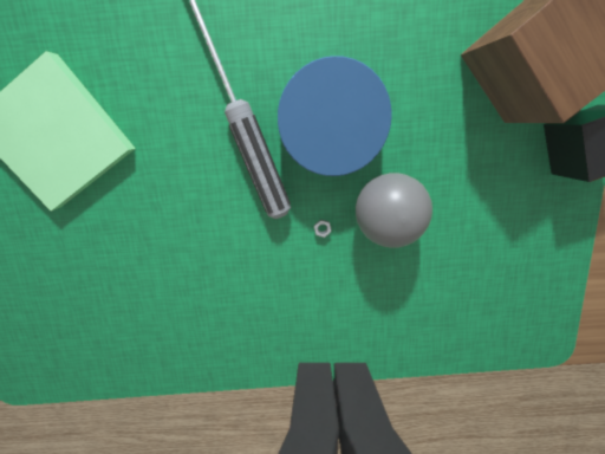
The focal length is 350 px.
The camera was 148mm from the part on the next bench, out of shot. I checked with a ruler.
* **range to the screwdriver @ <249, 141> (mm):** 196
